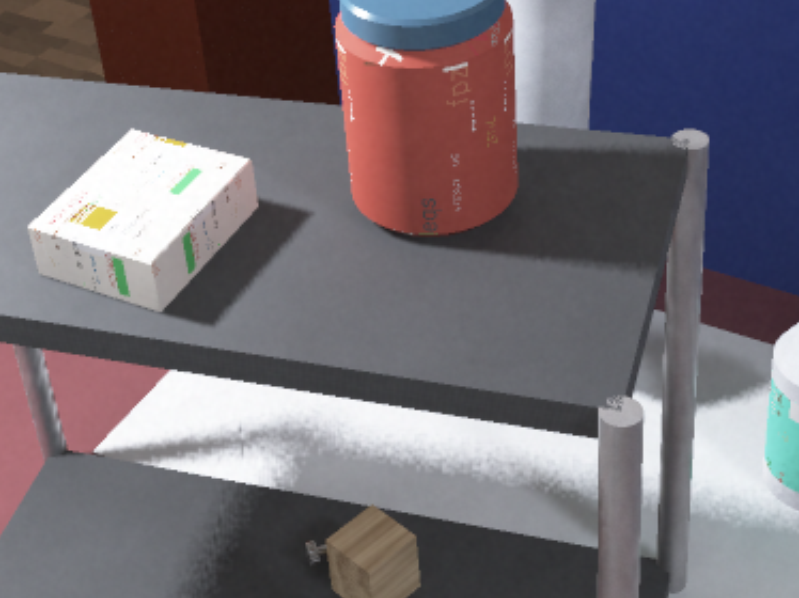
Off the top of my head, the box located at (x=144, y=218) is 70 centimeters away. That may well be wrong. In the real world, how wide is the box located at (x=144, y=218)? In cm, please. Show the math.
Distance ~ 74.6 cm
Opposite edges: (79, 284), (213, 150)
Span in the image = sqrt((213 - 79)**2 + (284 - 150)**2) = 190 px
Focal length ~ 1650 px
True span = distance * span in the image / focal length = 74.6 * 190 / 1650 = 8.6 cm
